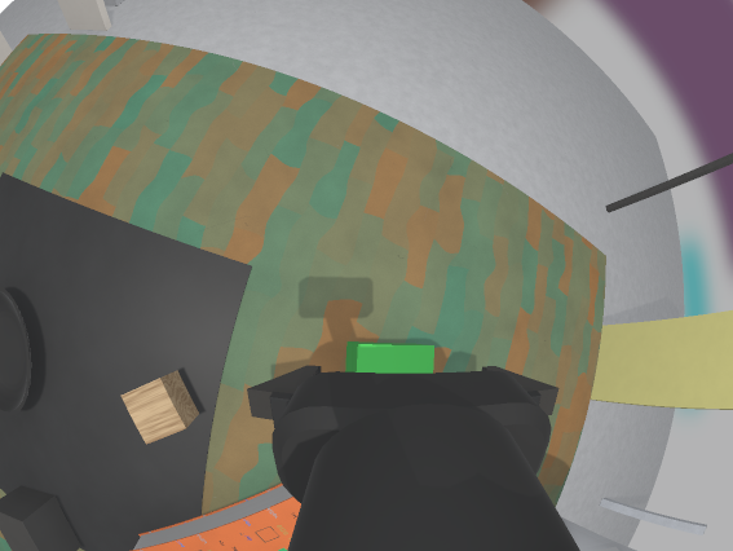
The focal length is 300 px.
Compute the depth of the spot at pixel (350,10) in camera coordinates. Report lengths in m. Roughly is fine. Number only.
1.33
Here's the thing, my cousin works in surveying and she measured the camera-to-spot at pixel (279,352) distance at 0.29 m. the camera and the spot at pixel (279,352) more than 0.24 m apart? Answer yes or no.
Yes
